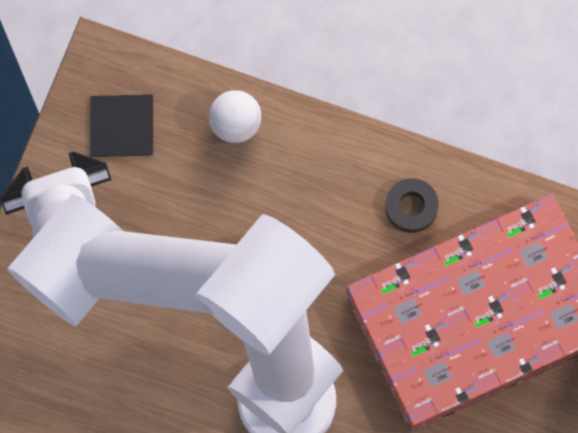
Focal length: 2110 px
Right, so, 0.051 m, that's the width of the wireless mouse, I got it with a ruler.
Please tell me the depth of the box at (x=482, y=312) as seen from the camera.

around 2.59 m

